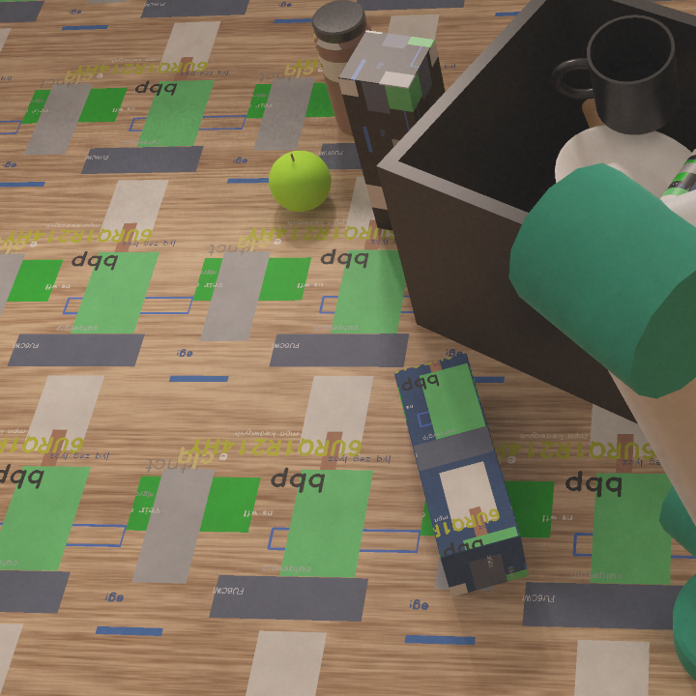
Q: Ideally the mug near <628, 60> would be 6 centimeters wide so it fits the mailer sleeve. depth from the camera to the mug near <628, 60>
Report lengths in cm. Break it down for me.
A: True size ~ 9.5 cm
Edges: (596, 108), (673, 38)
Size in the image = sqrt((673 - 596)**2 + (108 - 38)**2) = 104 px
Focal length ~ 1420 px
Distance from the camera = focal length * true size / size in the image = 1420 * 9.5 / 104 = 129.7 cm
